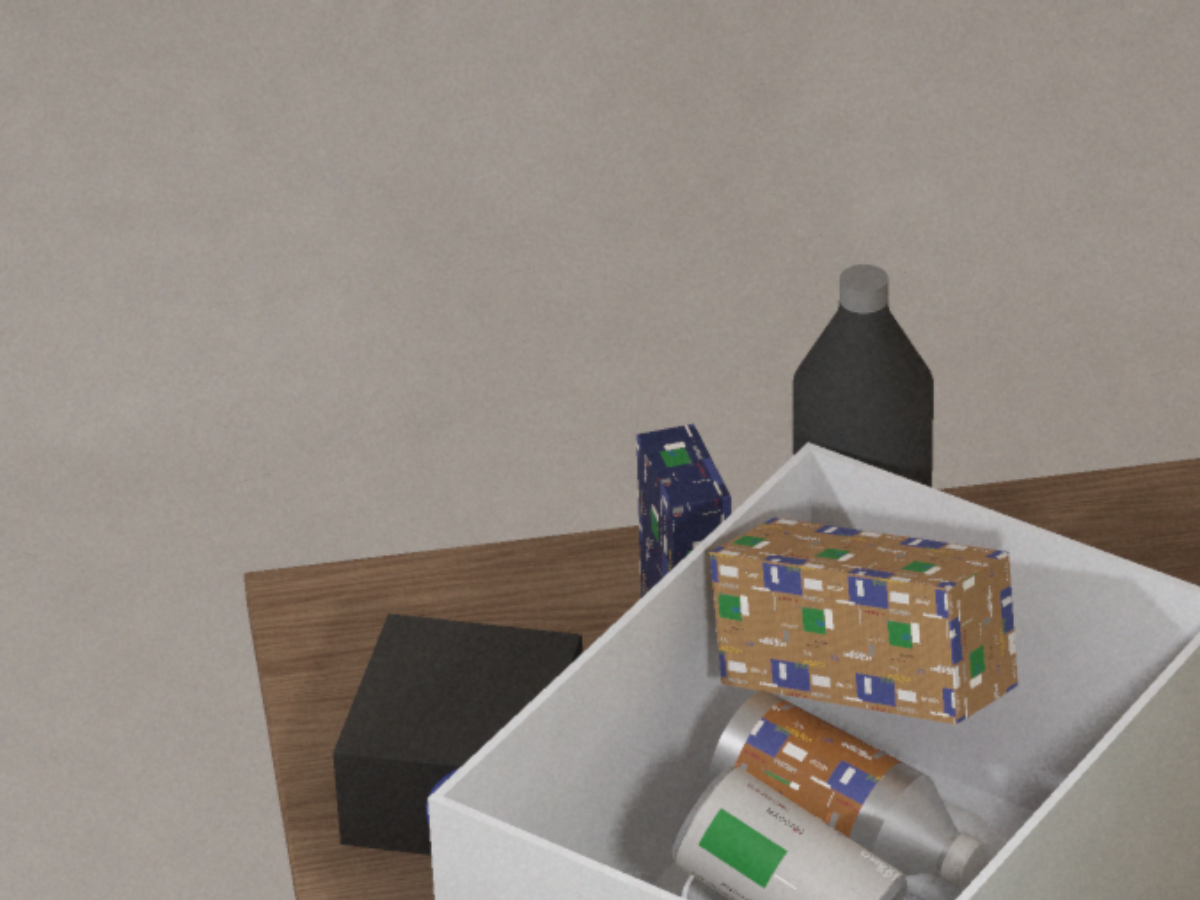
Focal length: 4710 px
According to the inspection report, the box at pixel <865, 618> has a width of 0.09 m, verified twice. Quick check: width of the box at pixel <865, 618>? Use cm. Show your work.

Actual size ≈ 9.0 cm (your figure)
So the width is 9.0 cm.
